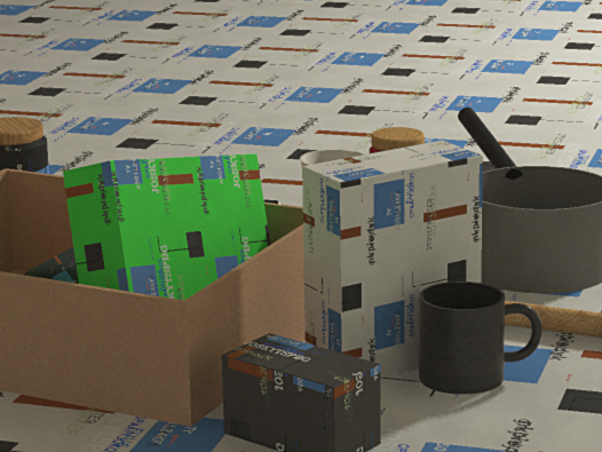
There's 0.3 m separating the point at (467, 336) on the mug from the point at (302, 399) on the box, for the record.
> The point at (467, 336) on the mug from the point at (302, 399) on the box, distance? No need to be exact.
0.3 m
